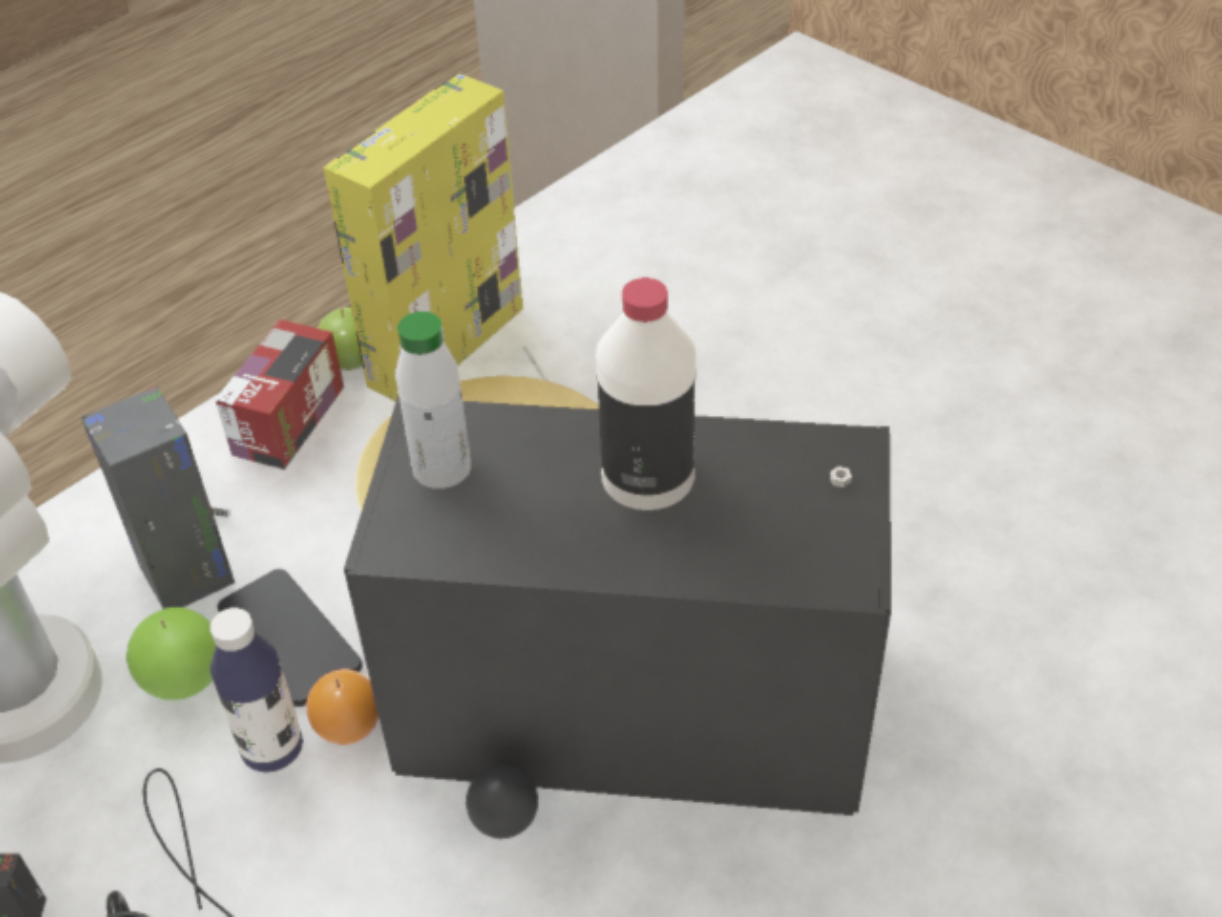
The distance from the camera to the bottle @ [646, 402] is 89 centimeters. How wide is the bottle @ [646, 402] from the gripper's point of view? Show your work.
Depth = 89.0 cm (given)
Edges: (598, 393), (694, 393)
Span in pixels = 694 - 598 = 96 px
Focal length ~ 1520 px
Real span = depth * span in pixels / focal length = 89.0 * 96 / 1520 = 5.6 cm
